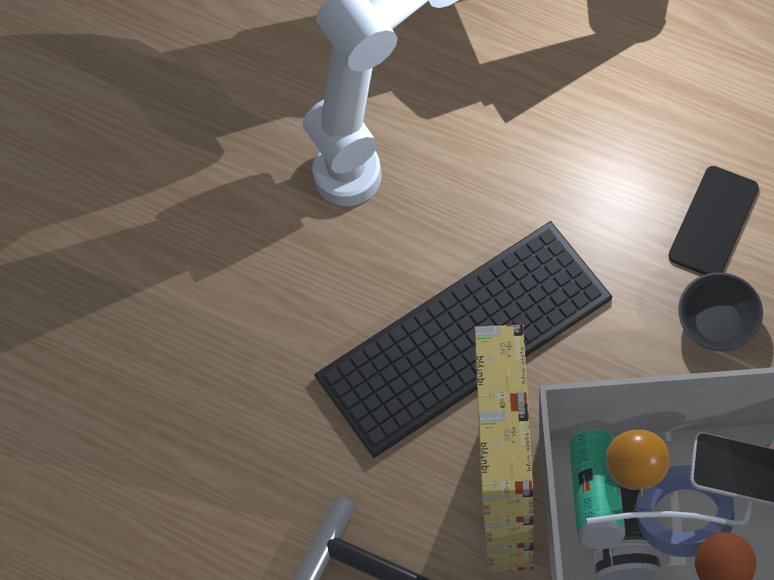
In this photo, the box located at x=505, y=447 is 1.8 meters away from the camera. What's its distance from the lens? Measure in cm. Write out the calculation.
Depth = 180.0 cm (from the question)
No estimate is needed, so the answer is 180.0 cm.
